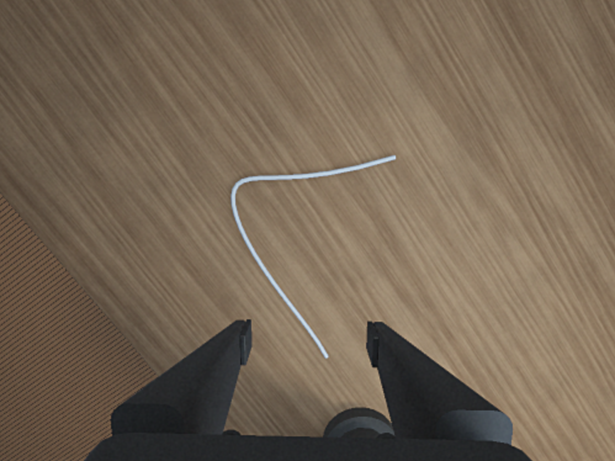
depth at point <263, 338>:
0.422 metres
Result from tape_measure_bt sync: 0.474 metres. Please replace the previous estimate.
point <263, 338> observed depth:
0.474 metres
